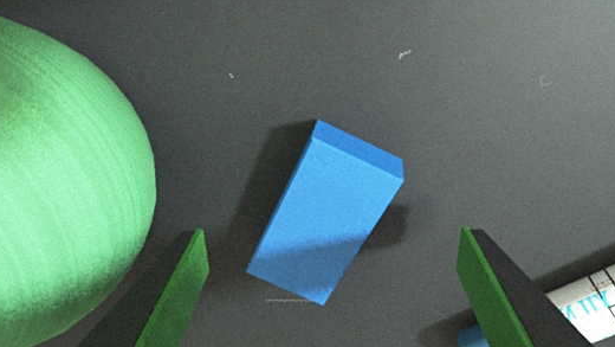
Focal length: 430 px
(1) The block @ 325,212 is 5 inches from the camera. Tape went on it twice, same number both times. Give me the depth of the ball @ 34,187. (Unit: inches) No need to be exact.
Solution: Depth: 3 inches.
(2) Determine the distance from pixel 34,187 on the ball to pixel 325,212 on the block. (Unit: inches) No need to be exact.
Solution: Straight line: 3 inches.
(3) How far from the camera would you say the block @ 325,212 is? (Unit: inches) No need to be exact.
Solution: Using the given value, 5 inches.
